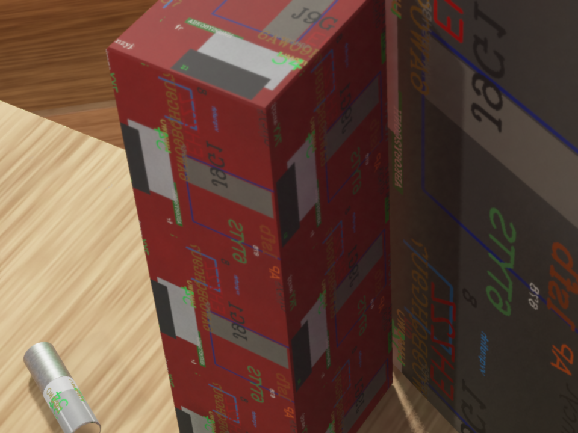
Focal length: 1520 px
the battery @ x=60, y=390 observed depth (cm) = 63.3
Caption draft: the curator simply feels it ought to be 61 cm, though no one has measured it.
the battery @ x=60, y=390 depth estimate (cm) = 63.3
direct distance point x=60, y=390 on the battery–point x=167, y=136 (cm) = 18.2
